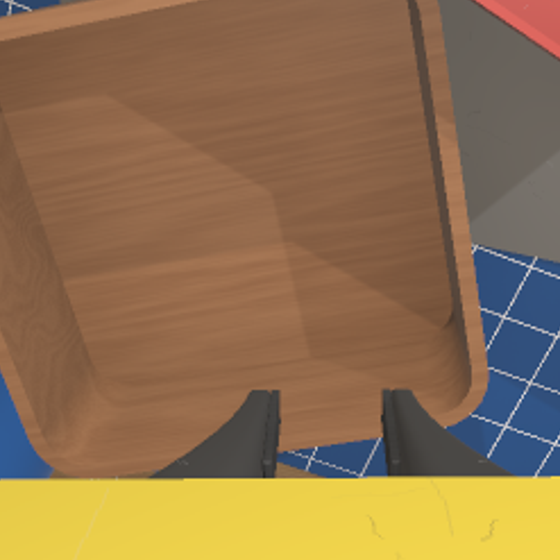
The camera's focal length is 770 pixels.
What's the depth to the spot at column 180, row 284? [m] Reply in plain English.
Roughly 0.316 m from the viewpoint.
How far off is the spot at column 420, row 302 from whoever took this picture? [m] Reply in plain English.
0.31 m from the camera.
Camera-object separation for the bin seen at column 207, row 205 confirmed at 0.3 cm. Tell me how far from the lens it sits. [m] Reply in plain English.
I think there's been a mix-up: it looks like 0.3 m, not 0.3 cm.
